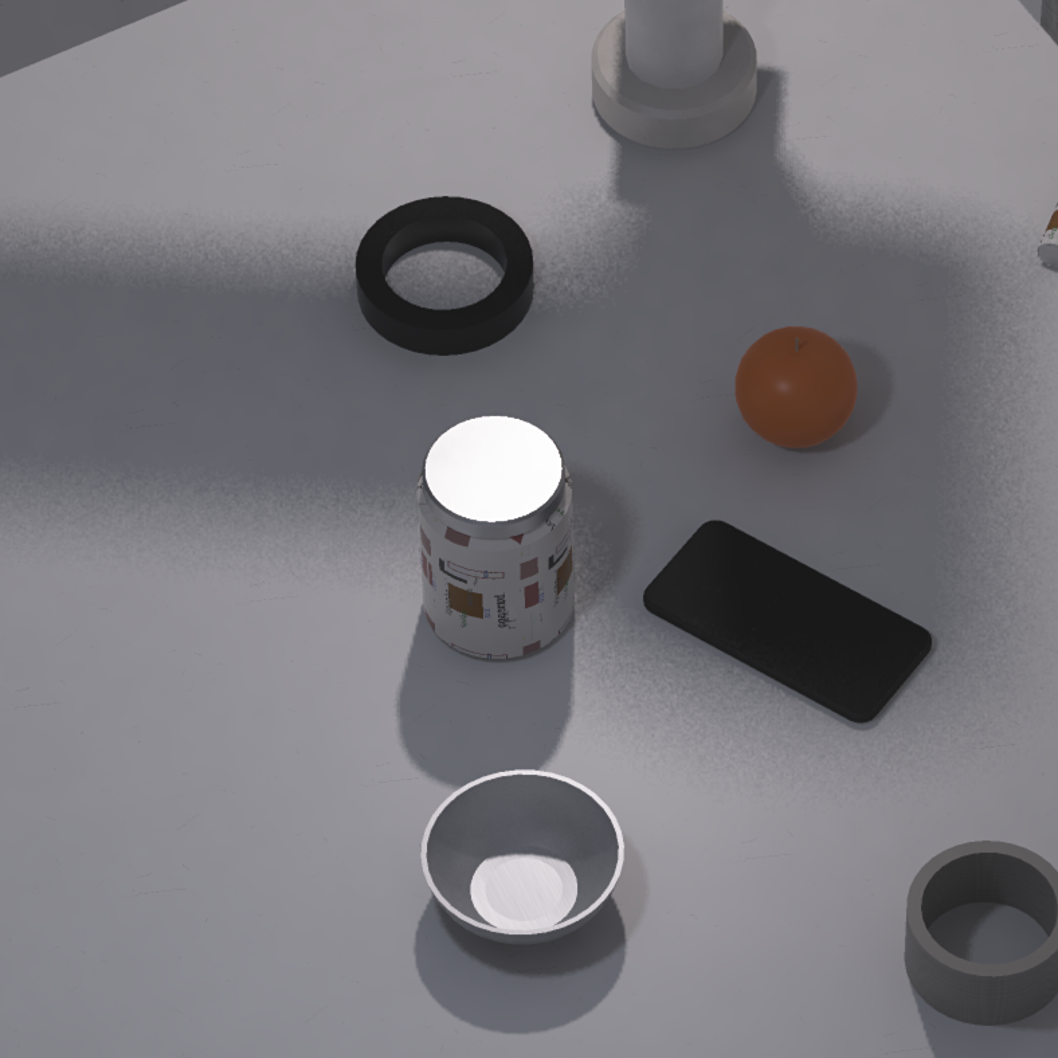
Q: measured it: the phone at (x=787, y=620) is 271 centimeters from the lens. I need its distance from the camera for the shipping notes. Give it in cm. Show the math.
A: Depth ≈ 271.0 cm (as stated)
Answer: 271.0 cm
